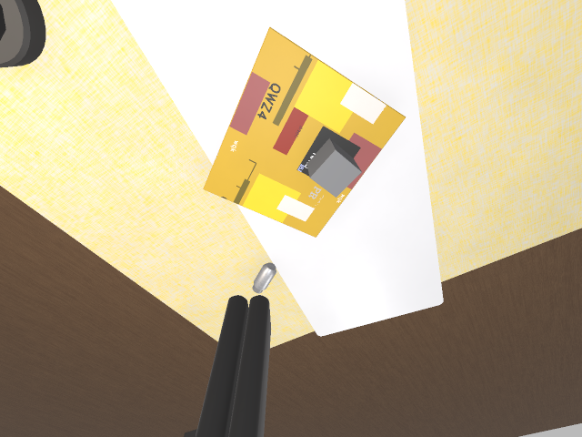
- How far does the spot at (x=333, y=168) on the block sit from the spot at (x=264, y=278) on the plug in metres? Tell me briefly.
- The distance is about 0.204 meters.
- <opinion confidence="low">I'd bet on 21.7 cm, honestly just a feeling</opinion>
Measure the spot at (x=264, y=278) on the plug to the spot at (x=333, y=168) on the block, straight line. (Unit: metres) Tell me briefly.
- About 0.204 meters apart.
